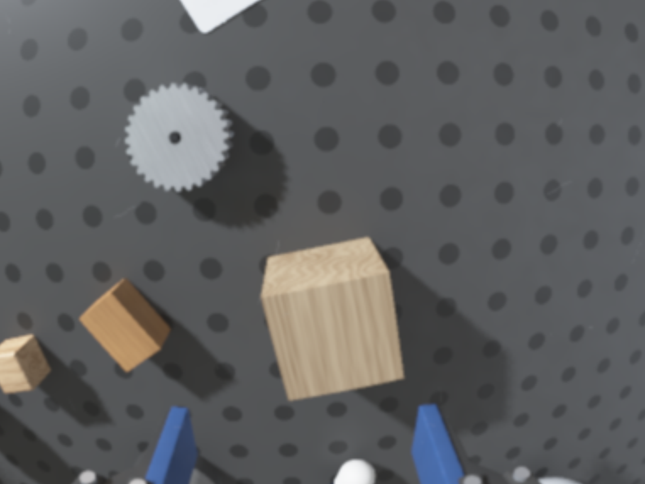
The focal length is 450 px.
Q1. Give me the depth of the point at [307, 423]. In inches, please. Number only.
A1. 10.8

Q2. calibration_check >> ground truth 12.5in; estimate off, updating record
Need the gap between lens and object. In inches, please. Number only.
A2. 12.5

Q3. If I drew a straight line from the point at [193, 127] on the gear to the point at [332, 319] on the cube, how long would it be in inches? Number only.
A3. 5

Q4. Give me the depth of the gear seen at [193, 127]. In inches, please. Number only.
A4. 9.2

